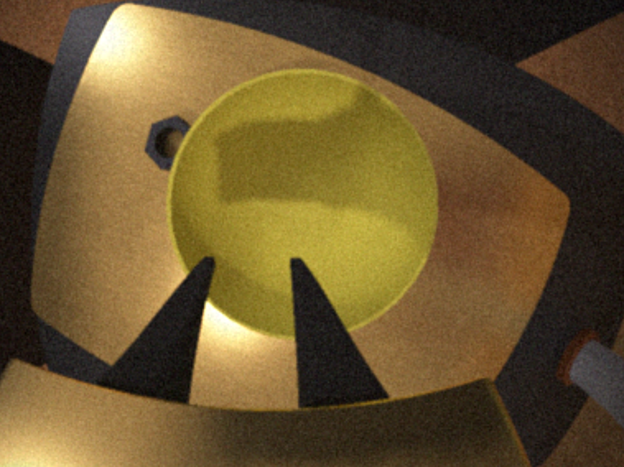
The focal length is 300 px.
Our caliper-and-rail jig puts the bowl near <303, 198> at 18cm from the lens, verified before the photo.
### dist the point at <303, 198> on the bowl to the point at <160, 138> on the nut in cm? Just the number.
10

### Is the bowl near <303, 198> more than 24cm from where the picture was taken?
no

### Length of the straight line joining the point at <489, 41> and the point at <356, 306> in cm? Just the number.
67

